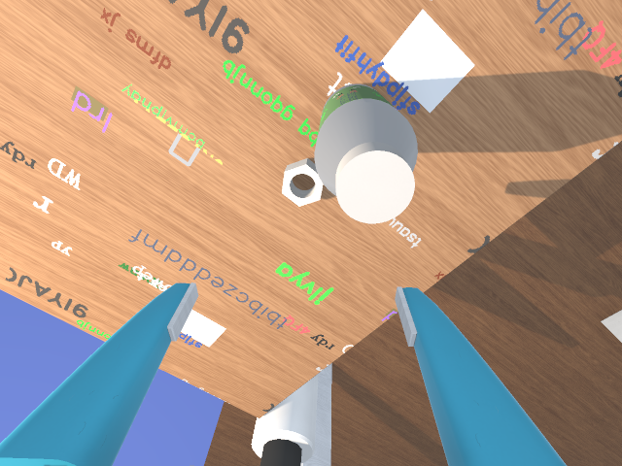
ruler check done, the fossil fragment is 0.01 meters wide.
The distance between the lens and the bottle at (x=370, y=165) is 0.119 meters.
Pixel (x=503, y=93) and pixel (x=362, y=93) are 0.125 meters apart.
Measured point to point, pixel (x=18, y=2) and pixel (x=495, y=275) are 1.616 meters apart.
